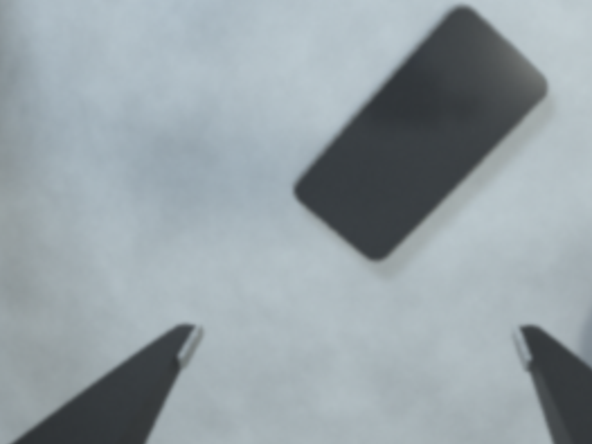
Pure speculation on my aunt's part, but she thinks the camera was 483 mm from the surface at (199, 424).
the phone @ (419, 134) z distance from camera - 313 mm
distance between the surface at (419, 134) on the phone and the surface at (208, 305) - 184 mm
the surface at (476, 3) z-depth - 289 mm
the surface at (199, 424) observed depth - 434 mm
